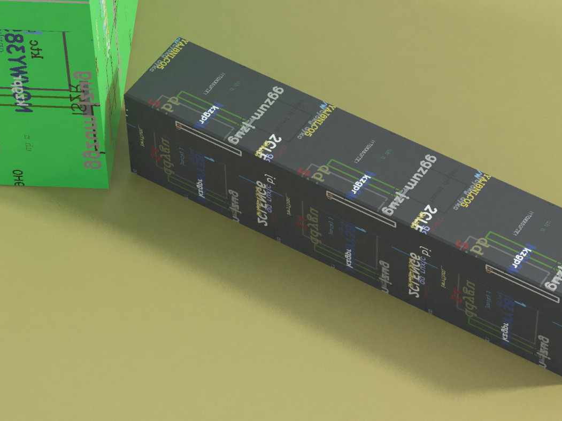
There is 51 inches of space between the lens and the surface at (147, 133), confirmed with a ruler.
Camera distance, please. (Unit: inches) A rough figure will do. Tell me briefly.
The depth of the surface at (147, 133) is 51 inches.
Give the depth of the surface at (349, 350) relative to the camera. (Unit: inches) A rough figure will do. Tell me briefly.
The surface at (349, 350) has a depth from the camera of 49 inches.
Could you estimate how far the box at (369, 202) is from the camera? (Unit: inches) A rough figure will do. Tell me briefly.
The distance between the lens and the box at (369, 202) is 48 inches.
